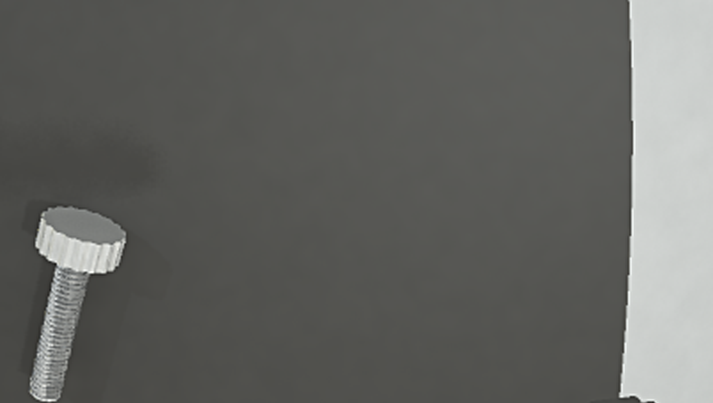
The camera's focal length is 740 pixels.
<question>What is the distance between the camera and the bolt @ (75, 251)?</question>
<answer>218 mm</answer>
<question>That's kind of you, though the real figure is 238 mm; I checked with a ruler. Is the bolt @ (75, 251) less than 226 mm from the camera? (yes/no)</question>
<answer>no</answer>
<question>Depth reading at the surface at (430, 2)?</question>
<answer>260 mm</answer>
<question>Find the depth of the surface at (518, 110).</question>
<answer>276 mm</answer>
